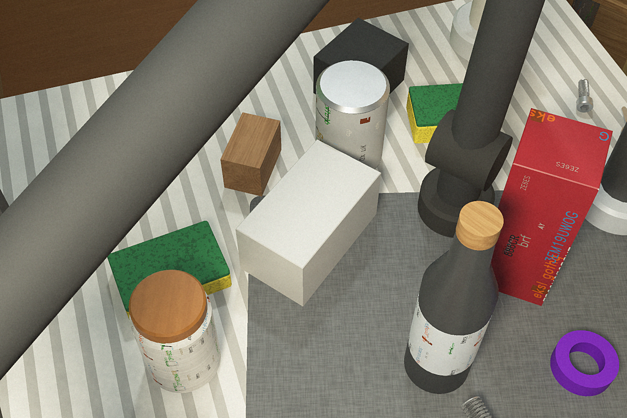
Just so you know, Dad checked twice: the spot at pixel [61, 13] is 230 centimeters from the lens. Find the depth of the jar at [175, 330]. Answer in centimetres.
Relative to the camera, the jar at [175, 330] sits at a depth of 62.6 centimeters.
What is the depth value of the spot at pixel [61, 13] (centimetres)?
The z-distance from the camera to the spot at pixel [61, 13] is 230 centimeters.
